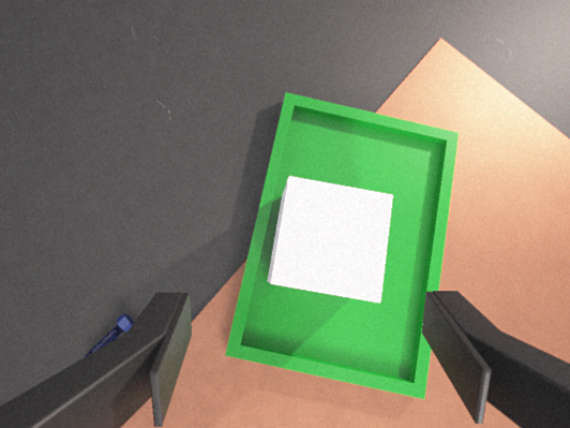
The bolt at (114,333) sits 25 cm from the camera.
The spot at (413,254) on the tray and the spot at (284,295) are 9 cm apart.
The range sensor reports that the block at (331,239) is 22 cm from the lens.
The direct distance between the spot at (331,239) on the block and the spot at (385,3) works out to 21 cm.
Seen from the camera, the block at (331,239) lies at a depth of 22 cm.
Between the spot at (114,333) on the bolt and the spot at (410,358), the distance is 19 cm.
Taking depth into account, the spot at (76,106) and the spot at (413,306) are 27 cm apart.
